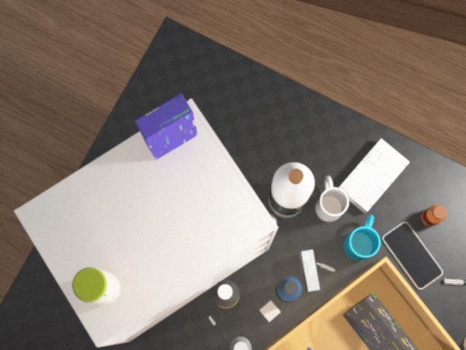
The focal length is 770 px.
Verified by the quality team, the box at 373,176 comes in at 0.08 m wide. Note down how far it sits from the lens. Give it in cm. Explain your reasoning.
Physical span ~ 8.0 cm (from the question)
Edges: (359, 164), (386, 187)
Span in pixels = sqrt((386 - 359)**2 + (187 - 164)**2) = 35 px
Depth = focal length * physical span / span in pixels = 770 * 8.0 / 35 = 176.0 cm
